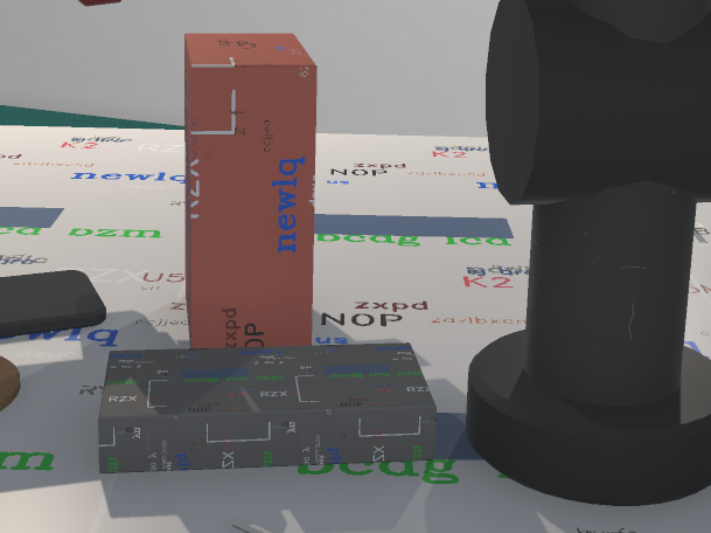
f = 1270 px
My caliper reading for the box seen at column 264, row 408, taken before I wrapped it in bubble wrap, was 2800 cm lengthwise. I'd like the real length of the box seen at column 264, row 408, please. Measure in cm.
It looks closer to 14.4 cm, so I'd double-check that 2800 cm.
